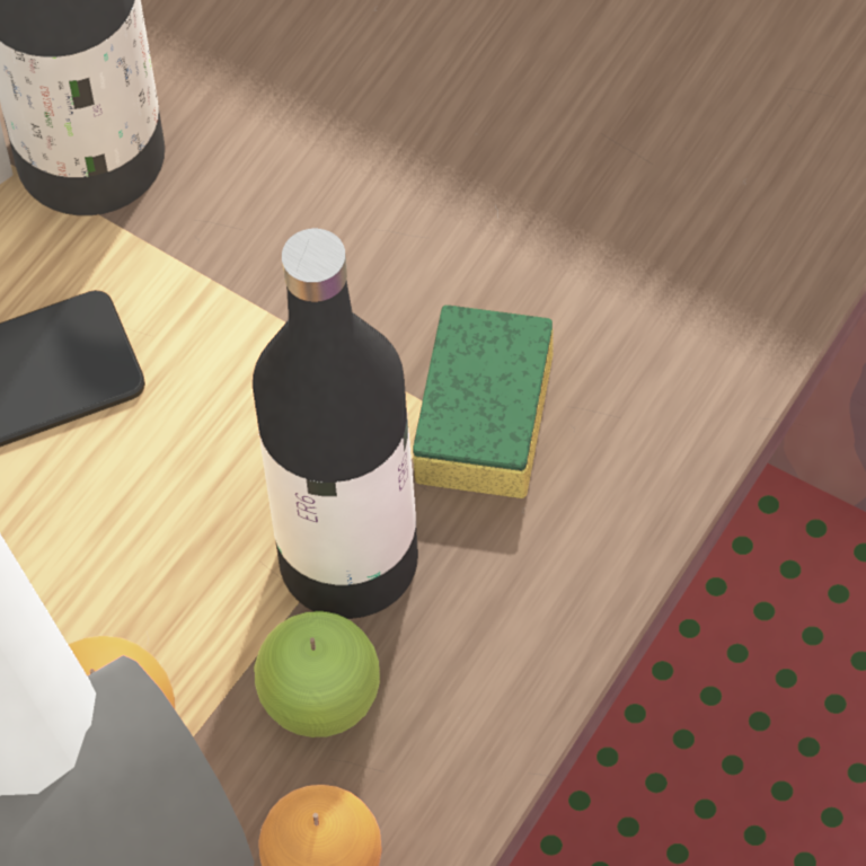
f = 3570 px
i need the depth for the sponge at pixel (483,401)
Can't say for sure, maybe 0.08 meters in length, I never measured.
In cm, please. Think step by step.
Actual size ≈ 10.2 cm
Opposite edges: (466, 490), (499, 312)
Size in the image = √((499 - 466)² + (490 - 312)²) = 181 px
Depth = focal length × actual size / size in the image = 3570 × 10.2 / 181 = 201.2 cm
